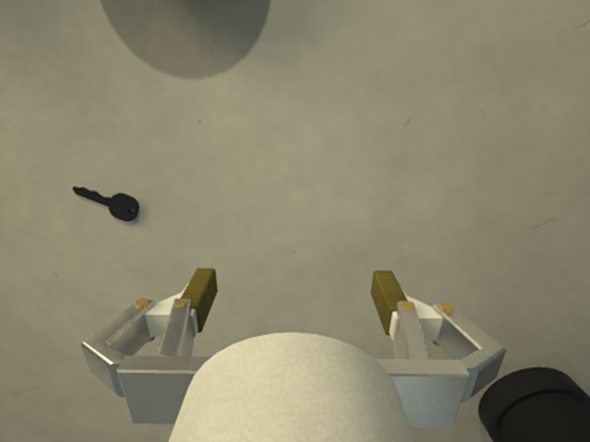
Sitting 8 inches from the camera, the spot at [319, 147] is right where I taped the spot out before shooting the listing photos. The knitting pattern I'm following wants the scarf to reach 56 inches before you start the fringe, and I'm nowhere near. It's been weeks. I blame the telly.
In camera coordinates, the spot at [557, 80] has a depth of 7 inches.
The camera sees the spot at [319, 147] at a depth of 8 inches.
